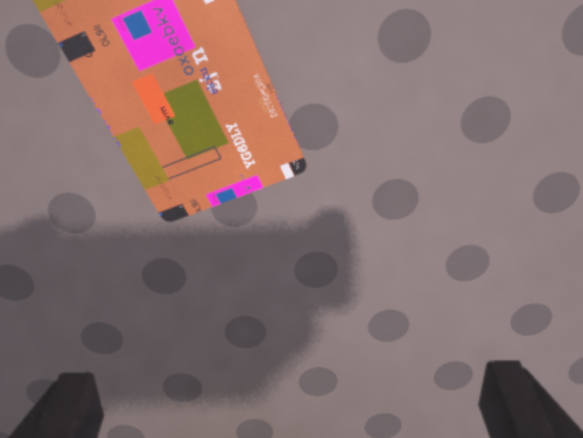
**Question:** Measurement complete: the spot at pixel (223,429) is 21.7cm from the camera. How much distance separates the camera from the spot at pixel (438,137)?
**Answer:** It's 16.5cm away.

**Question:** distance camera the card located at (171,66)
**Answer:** It's 15.3cm away.

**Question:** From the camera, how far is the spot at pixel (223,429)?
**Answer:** 21.7cm from the camera.

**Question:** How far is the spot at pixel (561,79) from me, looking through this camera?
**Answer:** That's 15.8cm.

